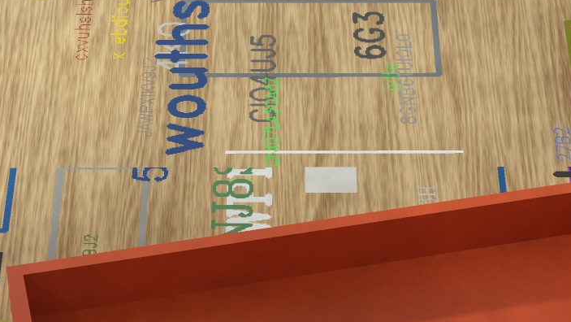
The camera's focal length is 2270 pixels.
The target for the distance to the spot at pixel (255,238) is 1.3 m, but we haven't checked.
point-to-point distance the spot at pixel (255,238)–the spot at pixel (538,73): 0.243 m
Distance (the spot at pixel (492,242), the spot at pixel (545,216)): 0.031 m
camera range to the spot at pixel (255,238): 1.173 m
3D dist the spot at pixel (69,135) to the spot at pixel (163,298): 0.145 m
